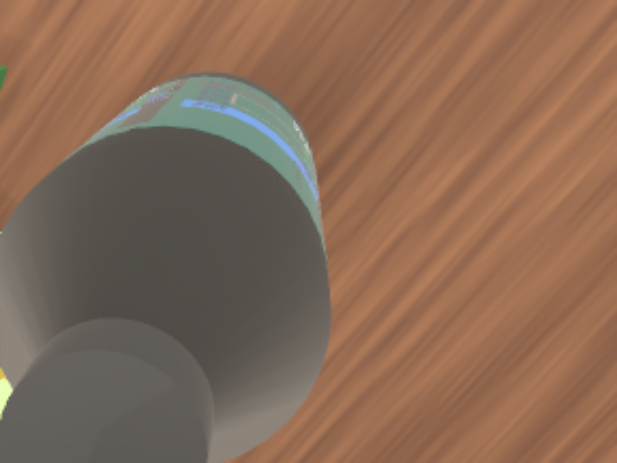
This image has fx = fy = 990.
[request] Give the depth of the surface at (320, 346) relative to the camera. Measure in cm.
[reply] Around 19.1 centimeters.
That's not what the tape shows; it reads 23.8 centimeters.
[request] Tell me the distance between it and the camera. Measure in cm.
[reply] 23.8 centimeters.
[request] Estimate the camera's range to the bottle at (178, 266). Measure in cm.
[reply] Around 20.2 centimeters.
